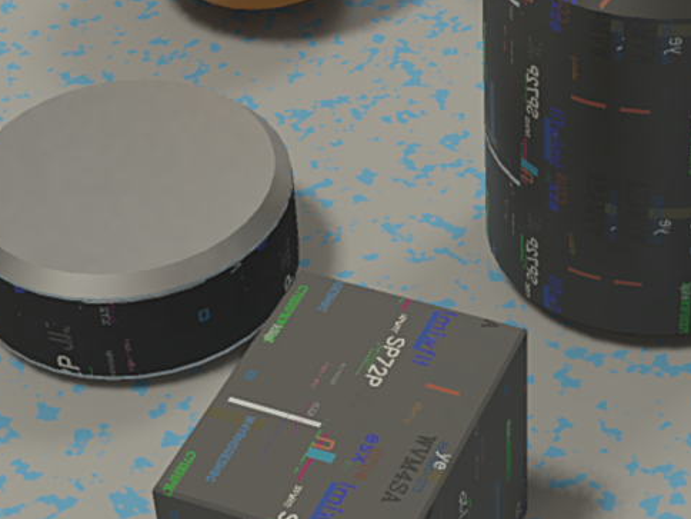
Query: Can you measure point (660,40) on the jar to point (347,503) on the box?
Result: approx 127 mm
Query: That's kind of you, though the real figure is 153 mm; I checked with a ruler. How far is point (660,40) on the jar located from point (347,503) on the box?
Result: It comes to 153 mm.
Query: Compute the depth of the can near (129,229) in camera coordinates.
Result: It's 630 mm away.
